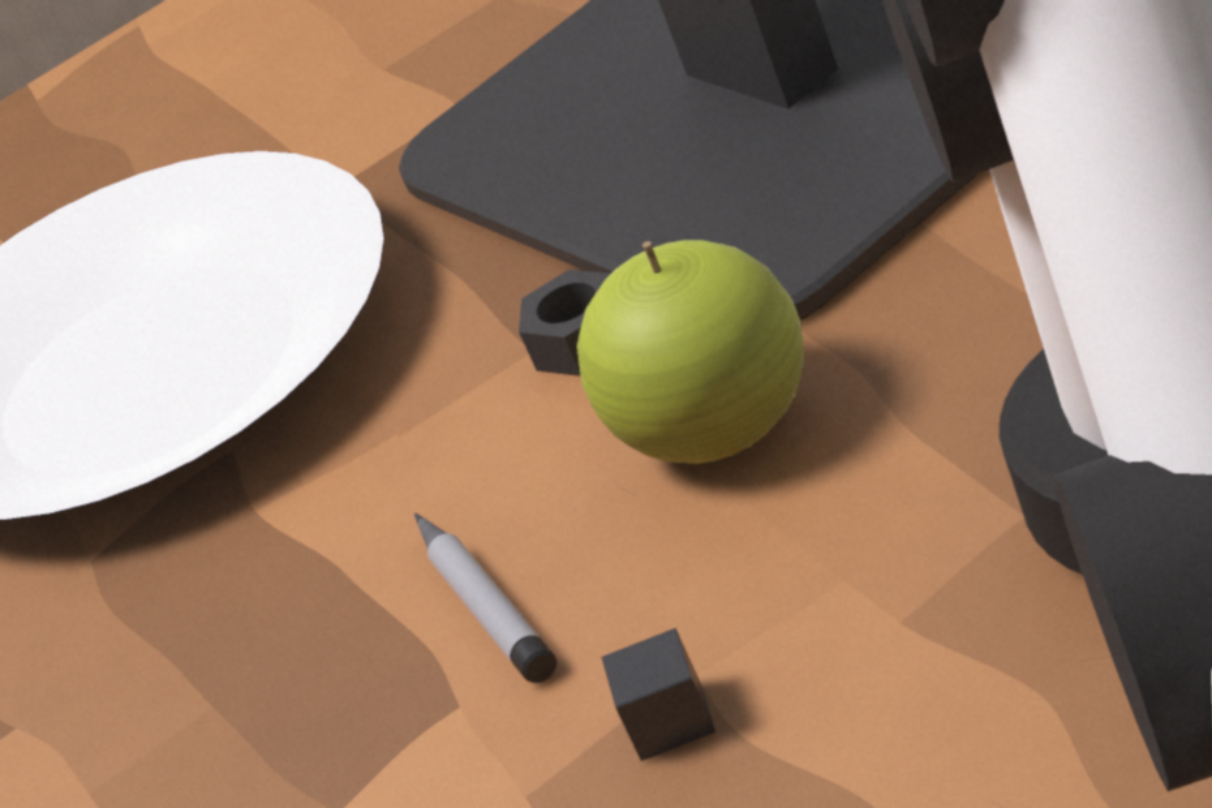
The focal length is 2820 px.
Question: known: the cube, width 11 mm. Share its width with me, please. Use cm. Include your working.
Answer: Real size ≈ 1.1 cm (as stated)
No estimate is needed, so the answer is 1.1 cm.
